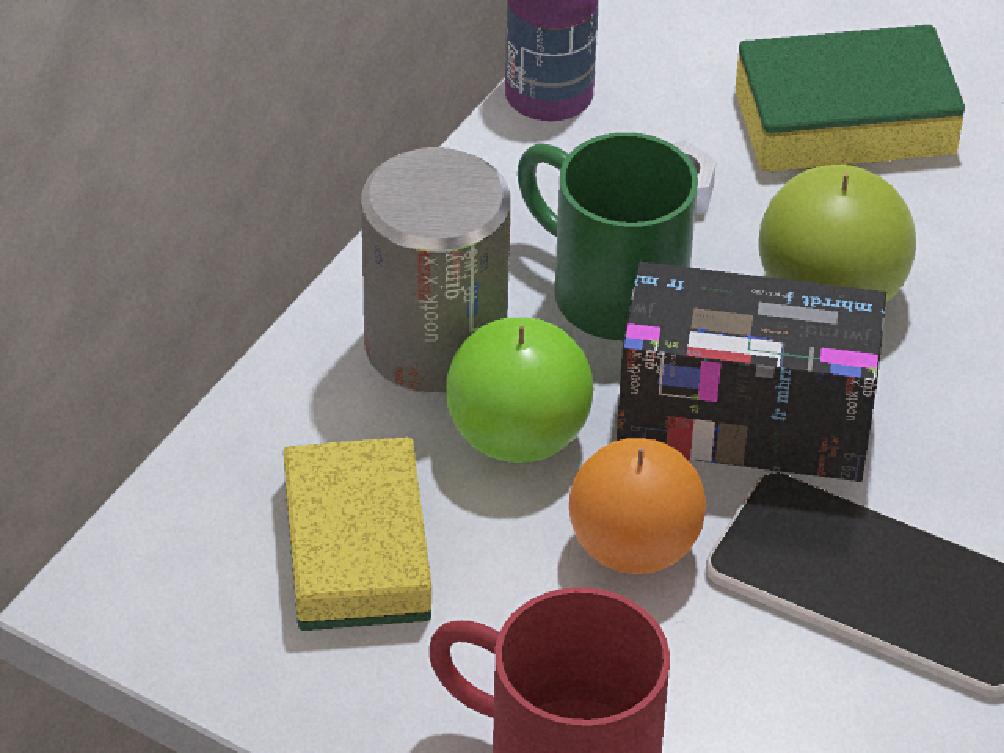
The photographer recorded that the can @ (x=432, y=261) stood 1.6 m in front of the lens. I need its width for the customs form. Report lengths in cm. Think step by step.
Depth = 160.0 cm, as given
Edge pixels: (363, 270), (507, 270)
Span in the image = 507 − 363 = 144 px
Focal length ≈ 3110 px
Actual span = depth × span in the image ÷ focal length = 160.0 × 144 ÷ 3110 = 7.4 cm
